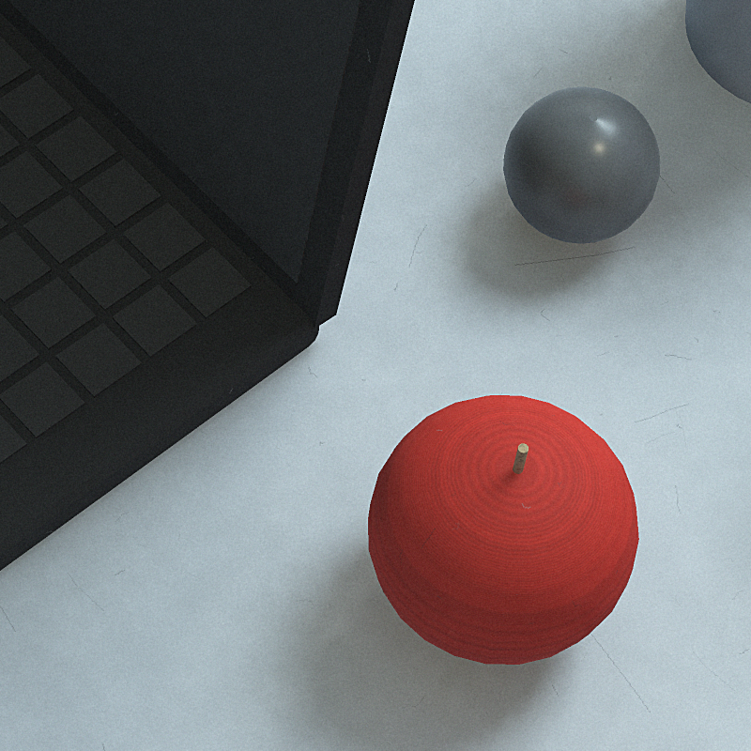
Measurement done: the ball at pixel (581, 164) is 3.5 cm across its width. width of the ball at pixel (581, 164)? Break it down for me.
True size = 3.5 cm (your figure)
Answer: 3.5 cm
